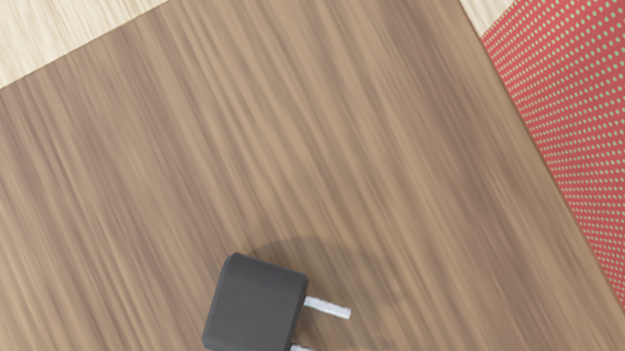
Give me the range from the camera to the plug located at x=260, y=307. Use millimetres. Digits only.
175

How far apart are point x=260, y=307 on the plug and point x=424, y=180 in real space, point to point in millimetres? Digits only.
80

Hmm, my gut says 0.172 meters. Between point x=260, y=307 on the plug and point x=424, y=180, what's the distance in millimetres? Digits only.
80

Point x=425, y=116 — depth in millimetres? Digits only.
195

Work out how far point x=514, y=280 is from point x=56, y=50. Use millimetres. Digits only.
1096

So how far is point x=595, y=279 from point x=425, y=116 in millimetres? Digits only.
89

